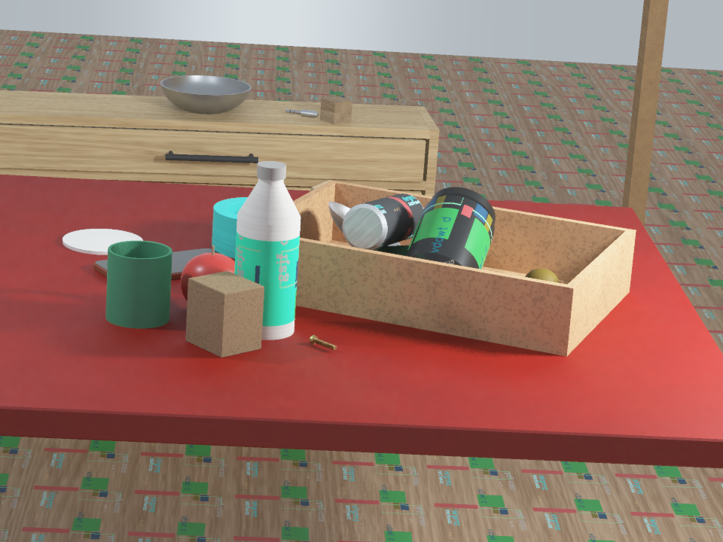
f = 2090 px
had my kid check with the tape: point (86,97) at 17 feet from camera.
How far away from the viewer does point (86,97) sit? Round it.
17 feet

